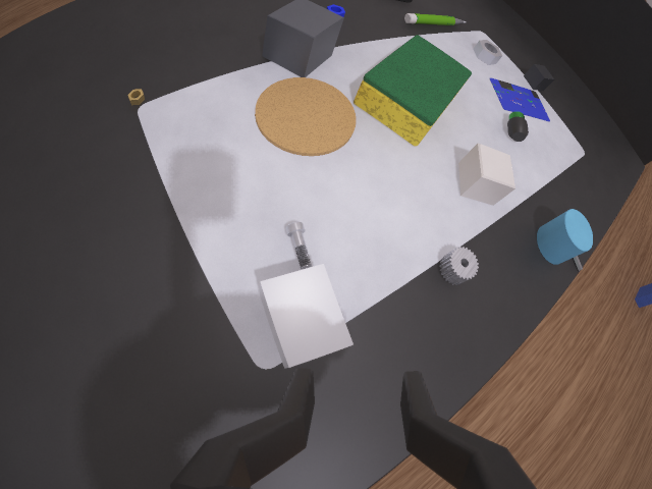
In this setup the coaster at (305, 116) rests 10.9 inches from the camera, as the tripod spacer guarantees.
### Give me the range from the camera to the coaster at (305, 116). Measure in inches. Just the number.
10.9

